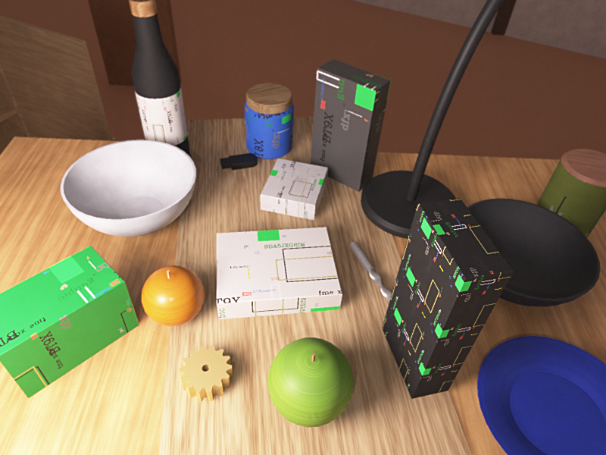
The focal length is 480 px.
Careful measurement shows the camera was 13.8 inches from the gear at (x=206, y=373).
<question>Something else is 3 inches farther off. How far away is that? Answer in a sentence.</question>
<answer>Going by the figure you gave, it's 16.8 inches.</answer>
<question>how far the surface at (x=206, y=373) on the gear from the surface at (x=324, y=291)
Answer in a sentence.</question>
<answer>I get 4.5 inches.</answer>
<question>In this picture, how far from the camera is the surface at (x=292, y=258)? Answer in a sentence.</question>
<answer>The camera is 16.7 inches from the surface at (x=292, y=258).</answer>
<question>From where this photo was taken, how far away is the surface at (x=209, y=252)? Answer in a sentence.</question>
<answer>It's 17.9 inches away.</answer>
